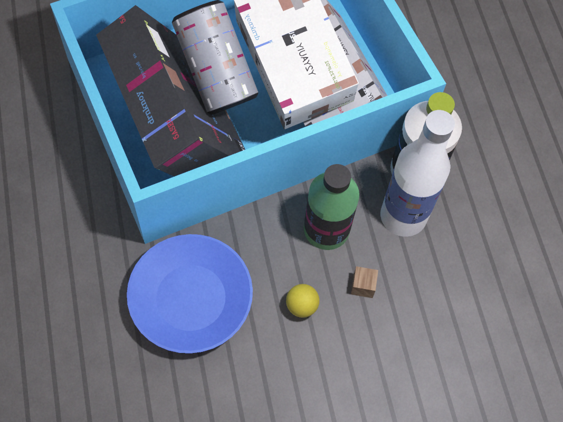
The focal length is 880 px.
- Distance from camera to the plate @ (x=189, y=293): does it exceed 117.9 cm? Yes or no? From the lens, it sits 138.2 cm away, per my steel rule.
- Yes.
